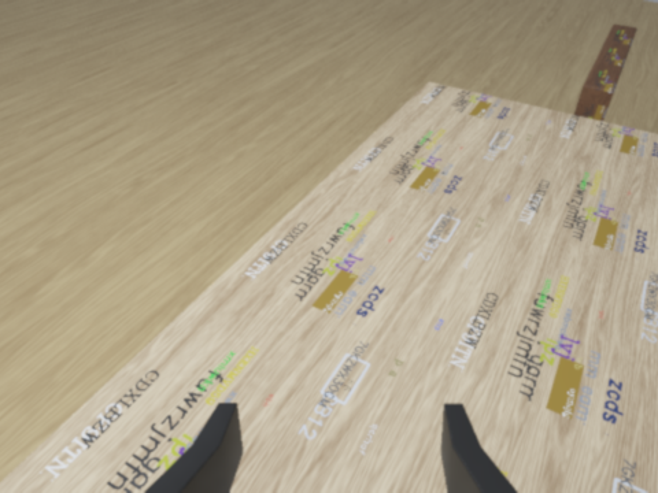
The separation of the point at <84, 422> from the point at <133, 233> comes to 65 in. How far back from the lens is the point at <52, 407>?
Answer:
59.9 in.
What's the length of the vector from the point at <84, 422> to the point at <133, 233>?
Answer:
I'll go with the given 65 in.
